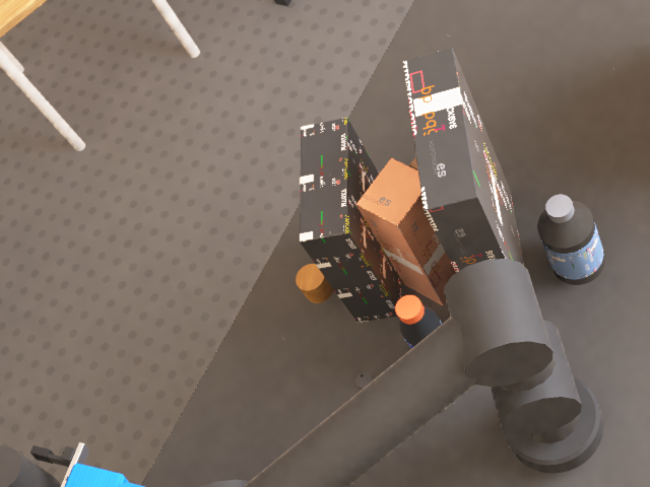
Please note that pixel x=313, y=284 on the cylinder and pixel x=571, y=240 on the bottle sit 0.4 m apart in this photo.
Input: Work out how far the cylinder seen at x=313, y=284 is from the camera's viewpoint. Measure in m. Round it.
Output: 1.8
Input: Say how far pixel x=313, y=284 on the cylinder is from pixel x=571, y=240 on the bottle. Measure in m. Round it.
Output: 0.4
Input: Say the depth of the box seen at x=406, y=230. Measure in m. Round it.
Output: 1.6
